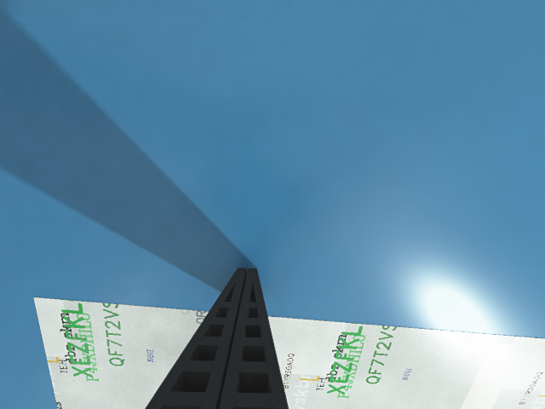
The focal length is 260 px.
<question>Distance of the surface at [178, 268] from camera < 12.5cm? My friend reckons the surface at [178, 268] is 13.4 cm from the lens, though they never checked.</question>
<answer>Yes.</answer>
